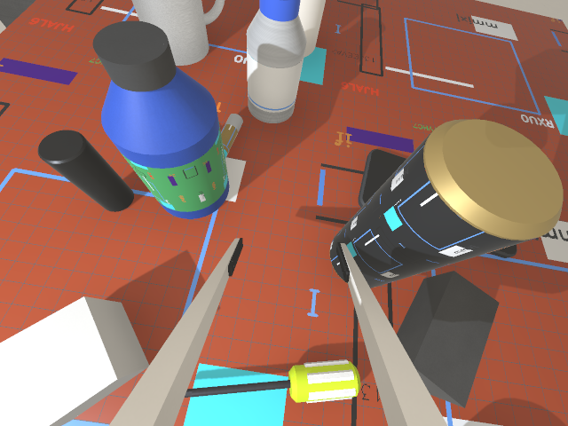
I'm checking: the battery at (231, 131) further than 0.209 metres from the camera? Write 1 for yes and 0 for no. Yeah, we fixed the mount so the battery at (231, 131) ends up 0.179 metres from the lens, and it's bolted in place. 0
